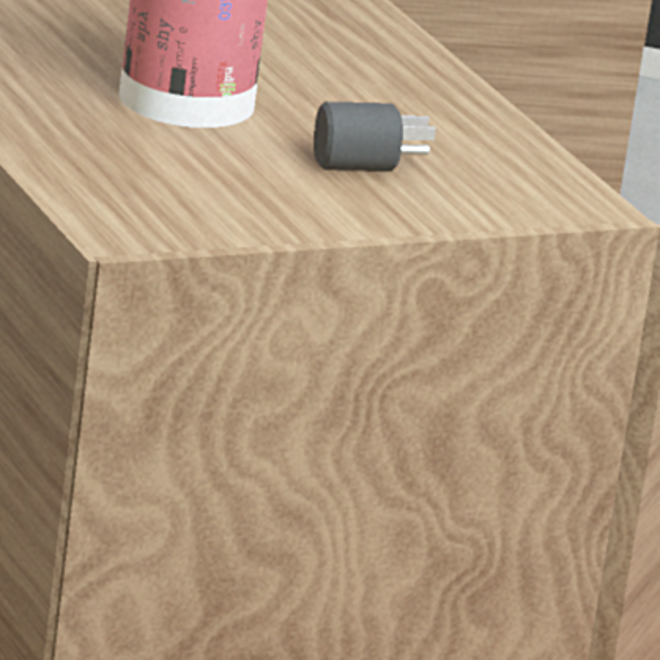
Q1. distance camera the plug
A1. around 7.2 ft

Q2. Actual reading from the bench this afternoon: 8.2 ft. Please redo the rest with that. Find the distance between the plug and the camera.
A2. 8.2 ft

